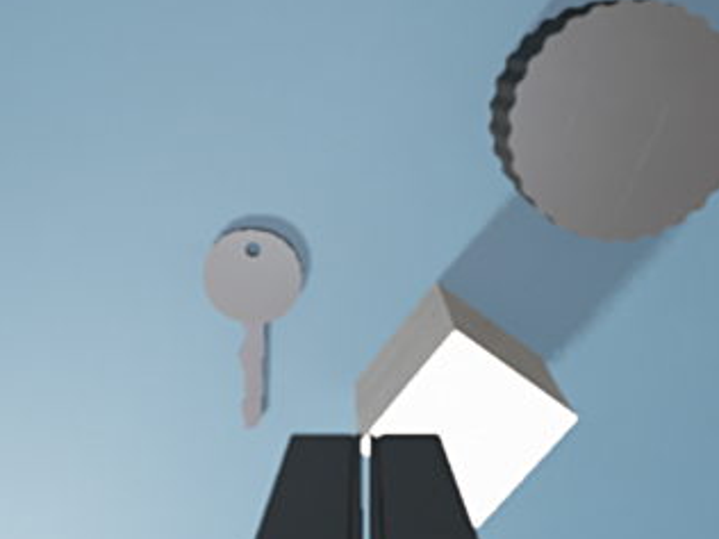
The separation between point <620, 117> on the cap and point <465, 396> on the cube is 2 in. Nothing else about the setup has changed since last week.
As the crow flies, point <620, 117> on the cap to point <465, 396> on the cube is 2 in.
